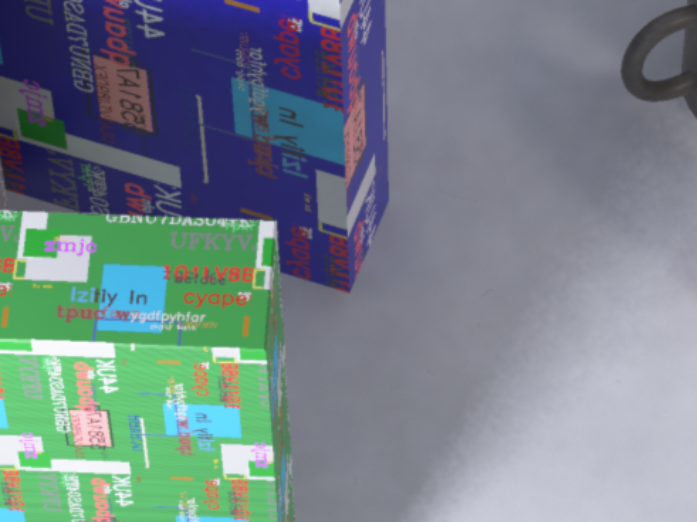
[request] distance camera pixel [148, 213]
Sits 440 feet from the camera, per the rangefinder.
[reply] I think there's been a mix-up: it looks like 6 feet, not 440 feet.
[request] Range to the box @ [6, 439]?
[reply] Roughly 5 feet
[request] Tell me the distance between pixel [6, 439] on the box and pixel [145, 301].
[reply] Roughly 0.3 feet
